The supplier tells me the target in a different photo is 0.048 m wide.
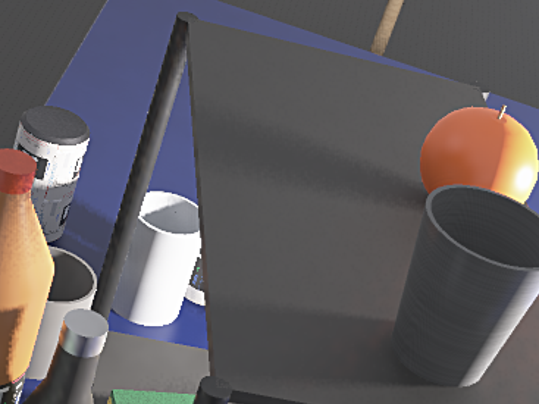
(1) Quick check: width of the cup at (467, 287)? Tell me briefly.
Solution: I'd put it at 0.072 m.
